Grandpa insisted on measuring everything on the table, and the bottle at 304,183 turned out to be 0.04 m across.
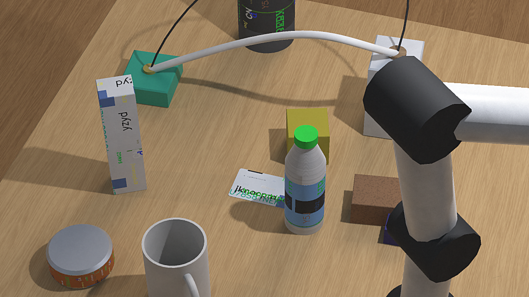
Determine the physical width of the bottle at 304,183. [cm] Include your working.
Physical span ≈ 4.0 cm (your figure)
So the width is 4.0 cm.
